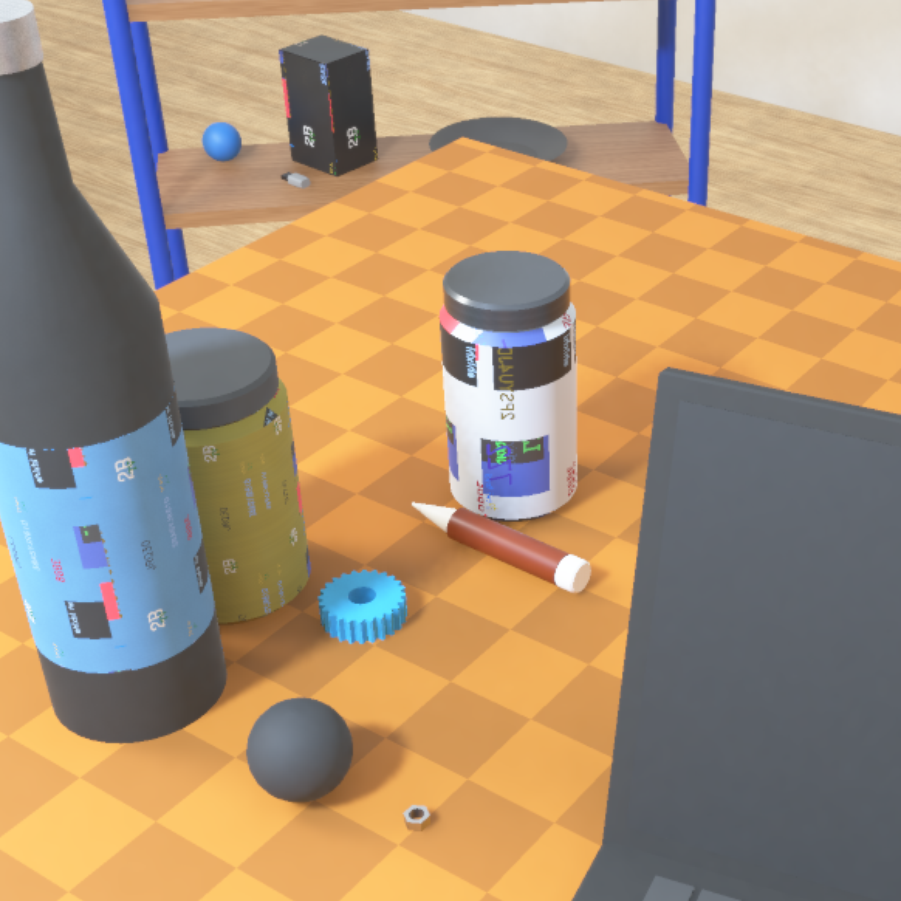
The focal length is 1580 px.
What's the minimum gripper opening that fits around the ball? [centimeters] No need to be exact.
4
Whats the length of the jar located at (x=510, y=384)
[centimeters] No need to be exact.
14
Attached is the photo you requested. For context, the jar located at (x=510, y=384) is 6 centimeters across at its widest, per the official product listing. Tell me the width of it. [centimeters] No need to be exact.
6
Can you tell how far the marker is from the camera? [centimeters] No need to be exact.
73
